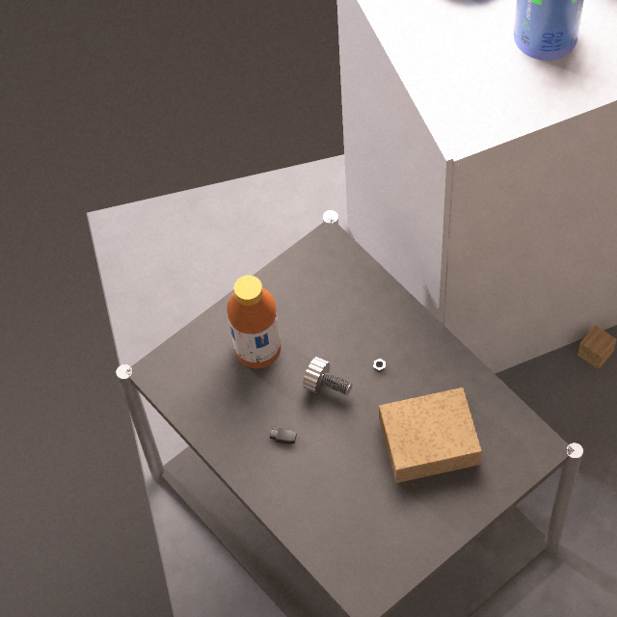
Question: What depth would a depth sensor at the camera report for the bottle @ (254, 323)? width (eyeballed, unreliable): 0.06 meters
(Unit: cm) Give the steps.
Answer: True size ≈ 5.2 cm
Edge pixels: (230, 325), (276, 318)
Size in pixels = √((276 − 230)² + (325 − 318)²) = 47 px
Focal length ≈ 1570 px
Distance from the camera = focal length × true size ÷ size in pixels = 1570 × 5.2 ÷ 47 = 173.7 cm
